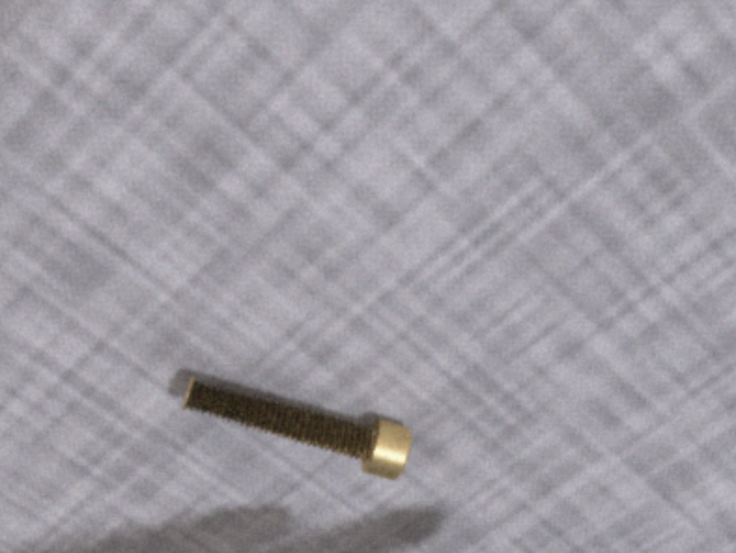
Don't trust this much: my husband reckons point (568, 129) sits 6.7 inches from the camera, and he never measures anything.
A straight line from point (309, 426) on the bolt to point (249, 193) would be 1.6 inches long.
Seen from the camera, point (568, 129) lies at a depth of 4.8 inches.
